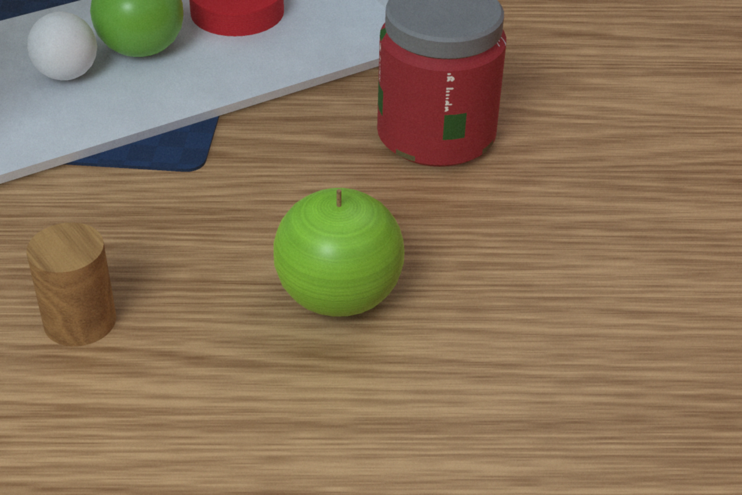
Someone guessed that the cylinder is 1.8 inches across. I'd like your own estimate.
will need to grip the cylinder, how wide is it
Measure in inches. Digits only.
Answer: 1.5
